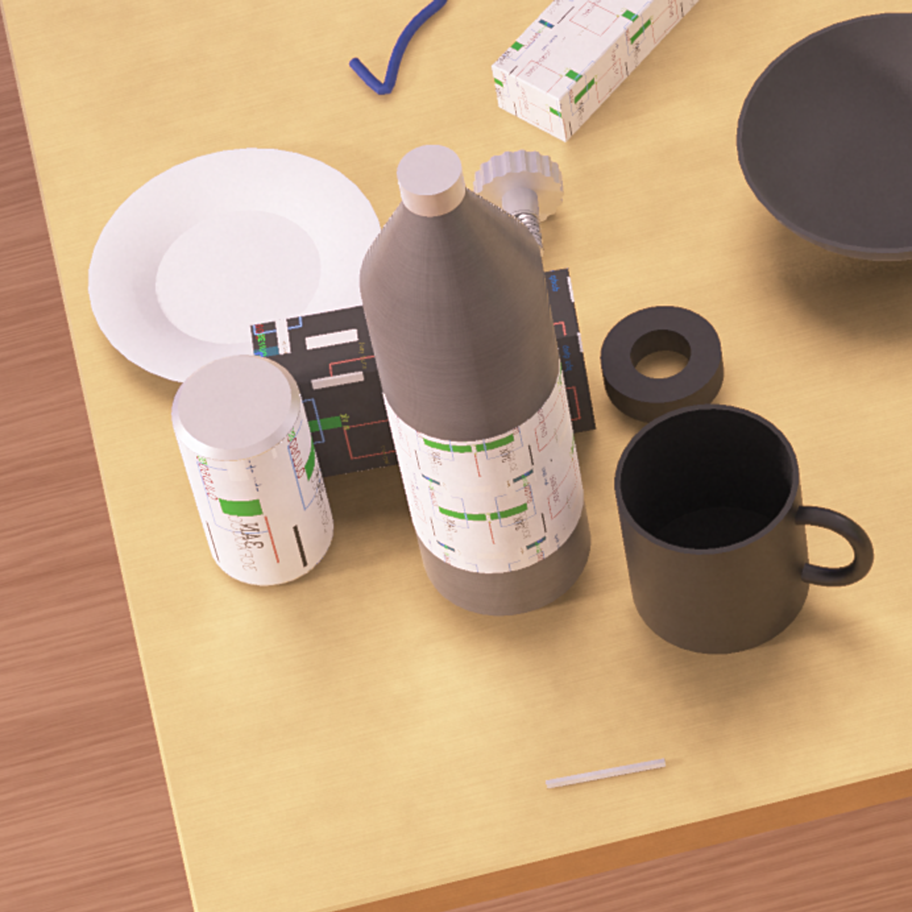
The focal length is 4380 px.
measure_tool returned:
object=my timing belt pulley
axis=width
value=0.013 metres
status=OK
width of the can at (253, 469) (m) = 0.07
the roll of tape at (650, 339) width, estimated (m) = 0.06
